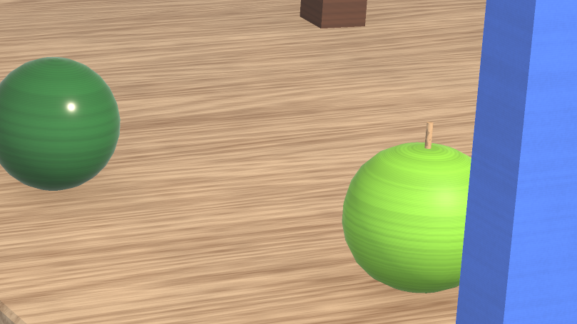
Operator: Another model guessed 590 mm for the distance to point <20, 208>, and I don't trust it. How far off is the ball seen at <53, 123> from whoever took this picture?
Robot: About 999 mm.
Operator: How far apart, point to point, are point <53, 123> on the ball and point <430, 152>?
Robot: They're about 168 mm apart.
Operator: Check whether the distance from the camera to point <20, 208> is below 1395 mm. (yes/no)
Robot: Yes.
